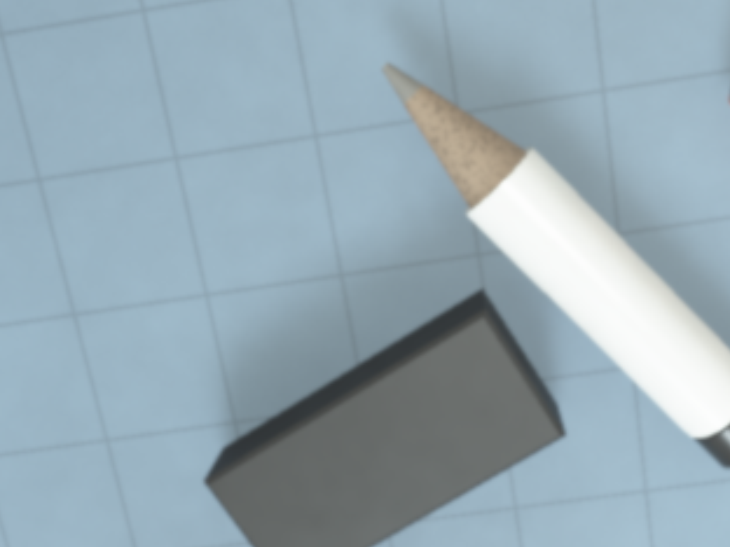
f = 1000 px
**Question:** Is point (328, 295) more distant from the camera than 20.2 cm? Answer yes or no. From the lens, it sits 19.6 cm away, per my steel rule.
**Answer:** no

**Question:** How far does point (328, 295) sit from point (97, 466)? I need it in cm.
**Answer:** 6.1 cm

